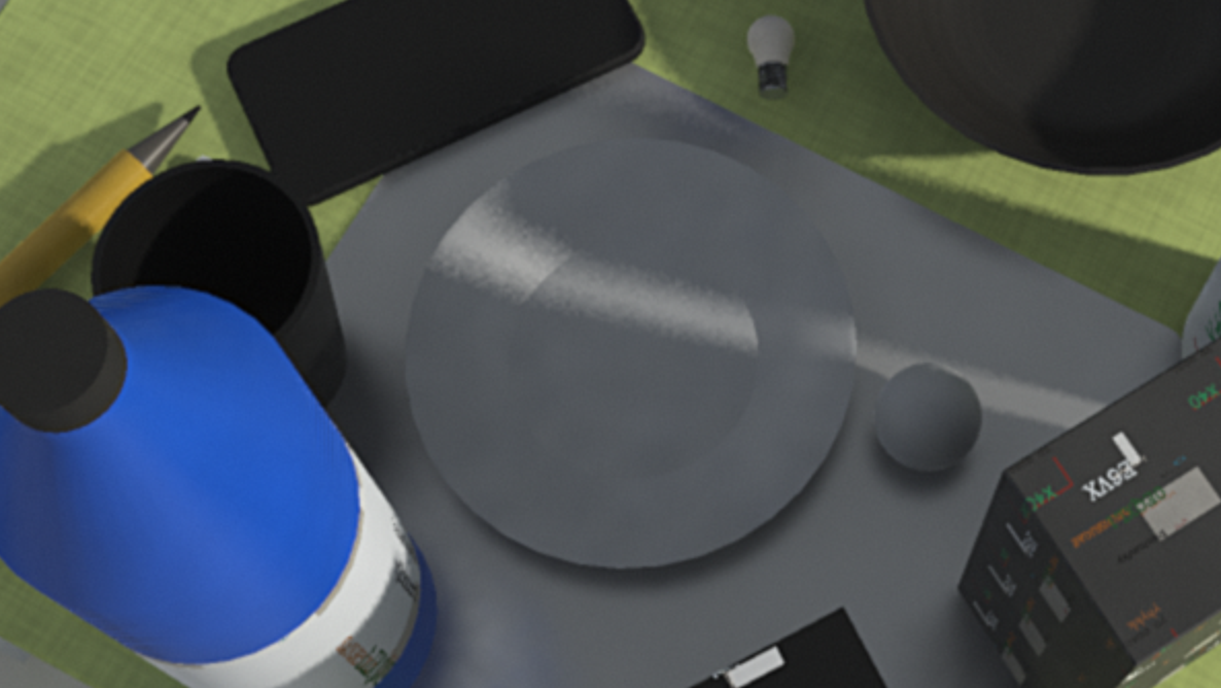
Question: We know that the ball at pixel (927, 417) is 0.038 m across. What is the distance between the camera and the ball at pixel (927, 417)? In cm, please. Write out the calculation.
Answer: Real size = 3.8 cm, as given
Opposite edges: (876, 417), (981, 417)
Size in pixels = 981 - 876 = 105 px
Focal length ~ 2090 px
Depth = focal length * real size / size in pixels = 2090 * 3.8 / 105 = 75.6 cm
